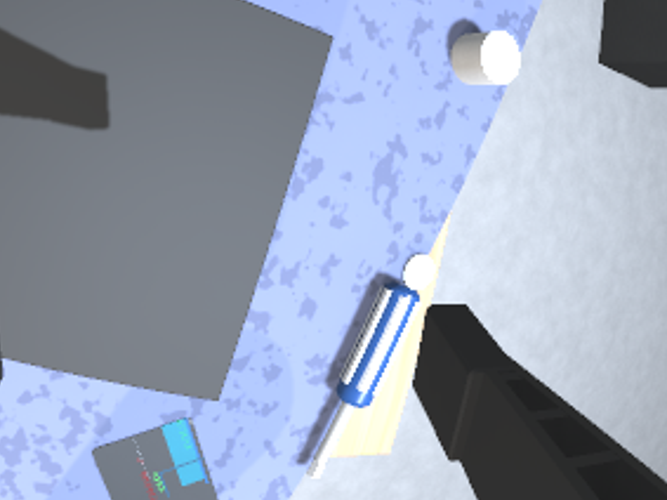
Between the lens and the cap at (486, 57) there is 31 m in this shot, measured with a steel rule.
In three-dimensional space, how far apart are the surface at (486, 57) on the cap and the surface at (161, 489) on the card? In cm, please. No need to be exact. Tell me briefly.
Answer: The distance is about 28 centimetres.
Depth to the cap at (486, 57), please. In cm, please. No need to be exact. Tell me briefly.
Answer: 31 m can't be right. It looks like about 31 centimetres.
